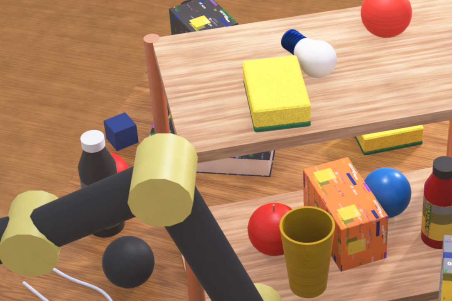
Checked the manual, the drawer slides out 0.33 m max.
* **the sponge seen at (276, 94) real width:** 0.06 m
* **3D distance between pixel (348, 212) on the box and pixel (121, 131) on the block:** 0.4 m
